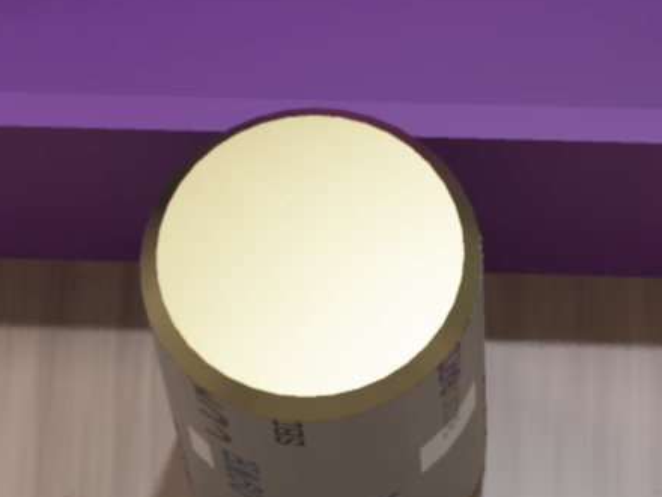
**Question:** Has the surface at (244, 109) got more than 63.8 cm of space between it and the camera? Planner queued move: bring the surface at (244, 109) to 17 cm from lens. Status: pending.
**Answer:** Yes.

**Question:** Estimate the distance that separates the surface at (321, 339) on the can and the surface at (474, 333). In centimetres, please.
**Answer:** Roughly 3.8 cm.

